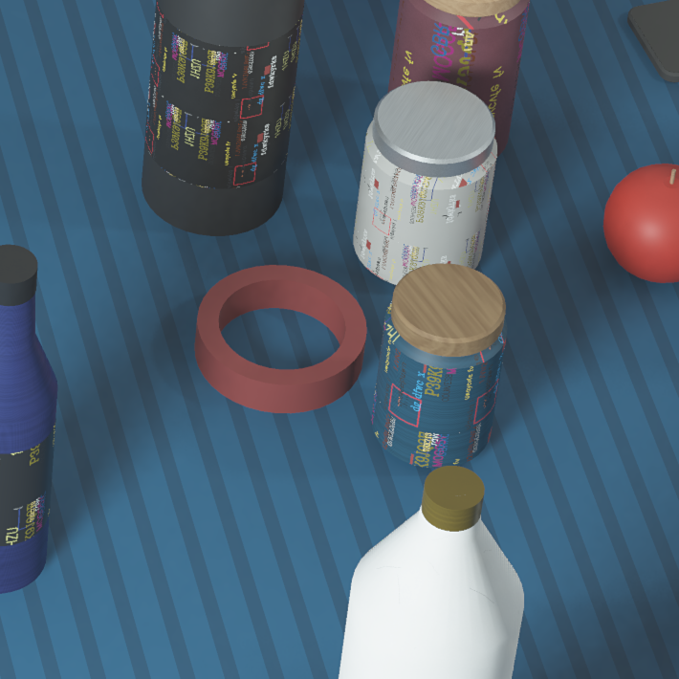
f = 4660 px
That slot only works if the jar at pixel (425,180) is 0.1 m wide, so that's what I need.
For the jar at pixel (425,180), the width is 0.08 m.
